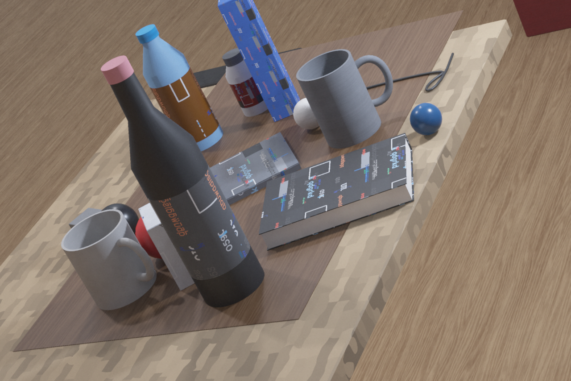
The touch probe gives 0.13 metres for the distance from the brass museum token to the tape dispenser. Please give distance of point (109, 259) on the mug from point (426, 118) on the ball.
0.42 metres

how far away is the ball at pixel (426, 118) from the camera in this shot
1.59 metres

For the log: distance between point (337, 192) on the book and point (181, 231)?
0.21 metres

